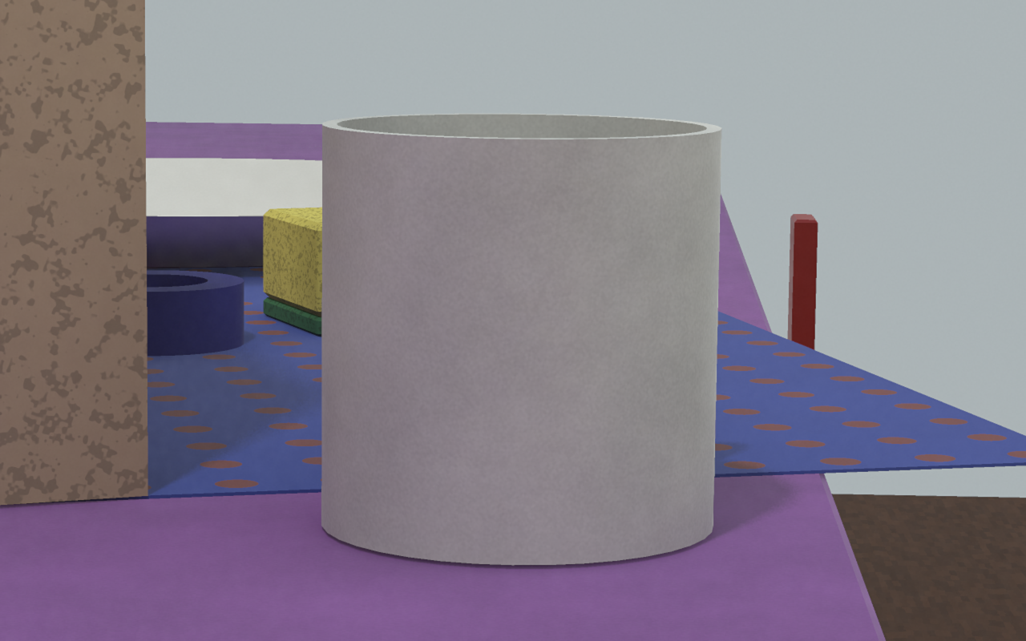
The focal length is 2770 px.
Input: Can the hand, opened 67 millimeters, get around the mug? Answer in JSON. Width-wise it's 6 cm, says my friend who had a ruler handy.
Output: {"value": true}
